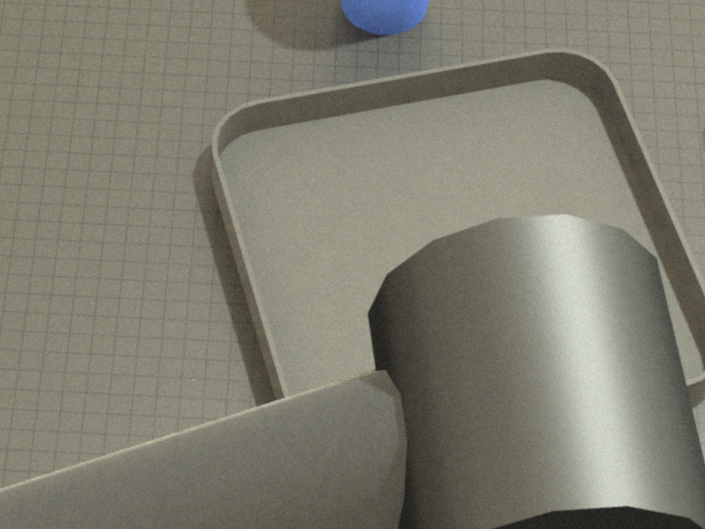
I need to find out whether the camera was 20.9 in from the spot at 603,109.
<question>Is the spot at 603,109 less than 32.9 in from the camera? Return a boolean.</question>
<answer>False</answer>
